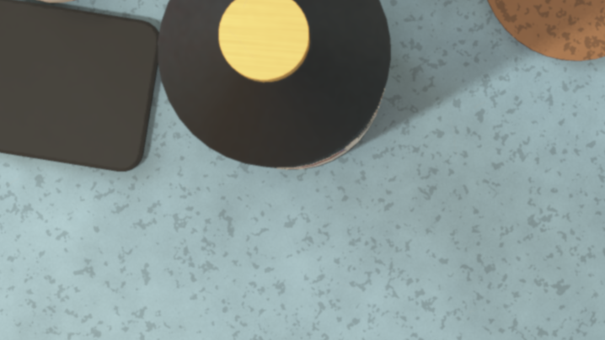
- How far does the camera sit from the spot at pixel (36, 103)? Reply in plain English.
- I'd estimate 920 mm.
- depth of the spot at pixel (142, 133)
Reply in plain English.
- I'd estimate 919 mm.
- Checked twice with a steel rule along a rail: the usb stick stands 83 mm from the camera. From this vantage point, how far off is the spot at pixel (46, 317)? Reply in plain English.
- Its depth is about 928 mm.
